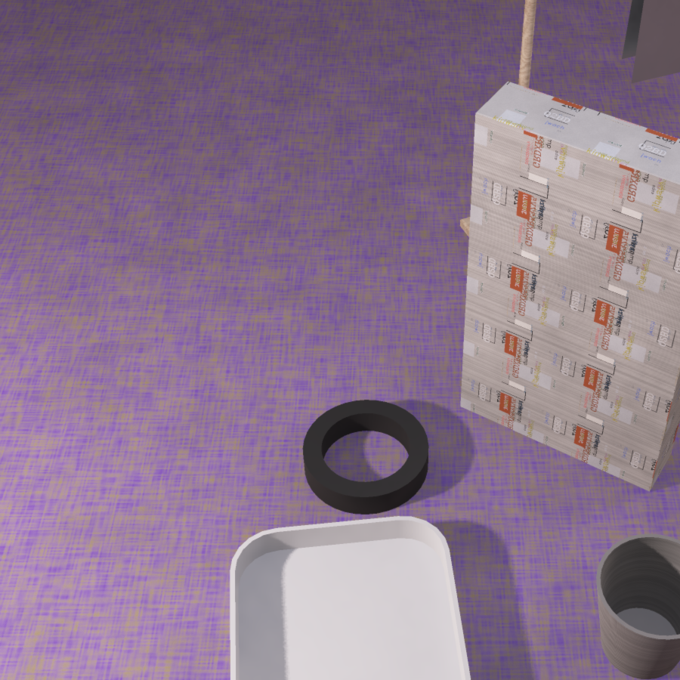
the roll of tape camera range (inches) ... 37
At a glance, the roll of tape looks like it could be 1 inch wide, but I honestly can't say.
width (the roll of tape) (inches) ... 4
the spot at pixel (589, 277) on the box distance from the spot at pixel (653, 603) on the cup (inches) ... 10
